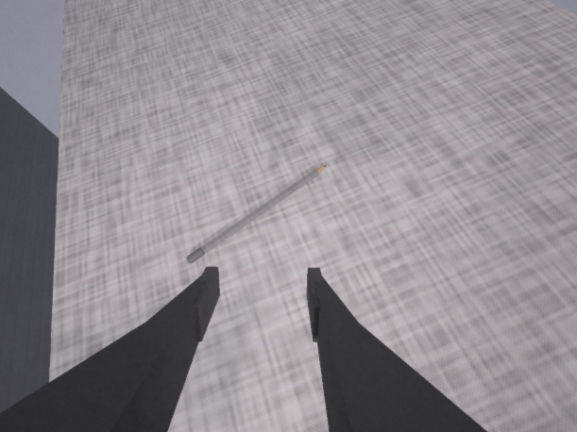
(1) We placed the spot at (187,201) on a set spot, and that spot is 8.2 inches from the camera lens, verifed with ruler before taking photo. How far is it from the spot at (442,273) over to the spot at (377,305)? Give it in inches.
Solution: Approximately 1.6 inches
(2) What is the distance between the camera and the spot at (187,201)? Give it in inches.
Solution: 8.2 inches
